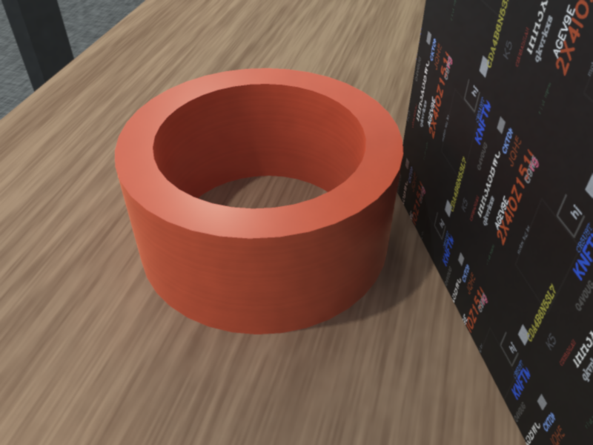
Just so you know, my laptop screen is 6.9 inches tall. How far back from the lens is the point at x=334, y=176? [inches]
9.6

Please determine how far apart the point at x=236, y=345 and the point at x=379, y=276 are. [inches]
2.4

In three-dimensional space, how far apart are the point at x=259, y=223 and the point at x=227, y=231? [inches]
0.4

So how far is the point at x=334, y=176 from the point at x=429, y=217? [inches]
1.8

